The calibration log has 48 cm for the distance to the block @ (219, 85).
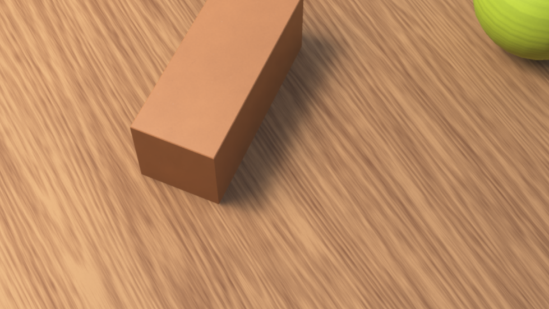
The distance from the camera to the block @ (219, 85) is 48 cm.
